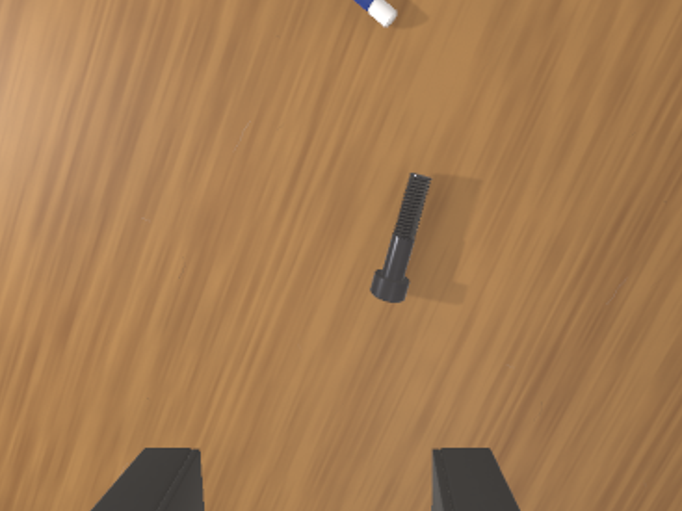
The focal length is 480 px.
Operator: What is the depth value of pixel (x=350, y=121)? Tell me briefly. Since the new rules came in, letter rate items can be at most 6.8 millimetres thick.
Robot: Along the camera's viewing axis, pixel (x=350, y=121) is 236 millimetres out.
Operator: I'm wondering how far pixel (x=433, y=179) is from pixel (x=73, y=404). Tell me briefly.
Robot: The straight-line distance between pixel (x=73, y=404) and pixel (x=433, y=179) is 238 millimetres.
